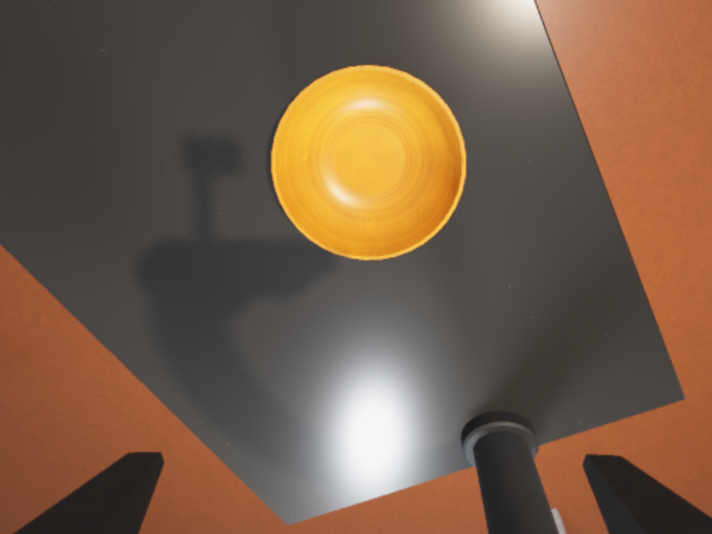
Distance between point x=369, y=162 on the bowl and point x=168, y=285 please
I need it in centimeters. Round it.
approximately 26 cm
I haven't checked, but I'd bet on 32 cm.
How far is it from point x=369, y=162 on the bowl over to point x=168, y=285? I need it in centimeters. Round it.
approximately 26 cm
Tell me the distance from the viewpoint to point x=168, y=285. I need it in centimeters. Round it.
approximately 47 cm
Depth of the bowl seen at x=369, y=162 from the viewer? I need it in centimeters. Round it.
approximately 39 cm
